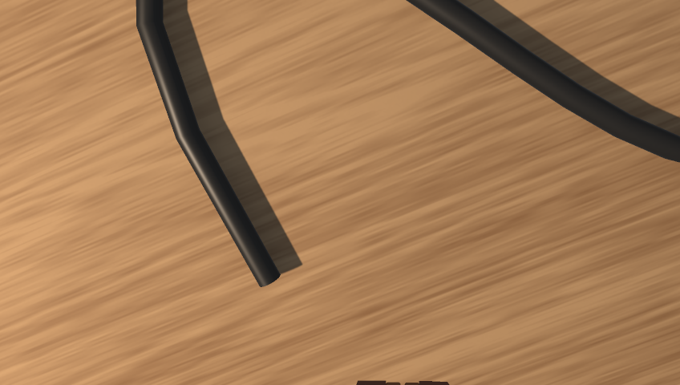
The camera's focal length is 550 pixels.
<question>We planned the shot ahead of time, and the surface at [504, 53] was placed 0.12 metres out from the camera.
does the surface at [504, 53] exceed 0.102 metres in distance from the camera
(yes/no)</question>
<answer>yes</answer>
